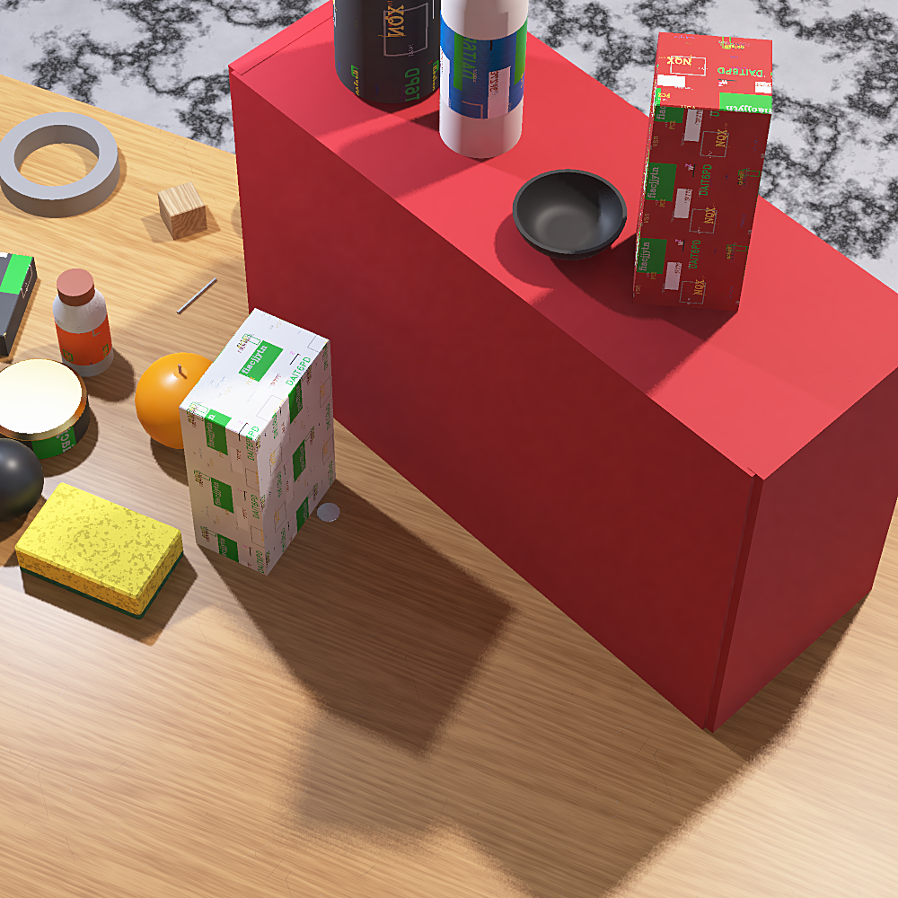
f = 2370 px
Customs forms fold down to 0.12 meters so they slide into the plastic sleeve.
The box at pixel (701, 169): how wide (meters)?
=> 0.07
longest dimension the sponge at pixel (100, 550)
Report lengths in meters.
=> 0.11
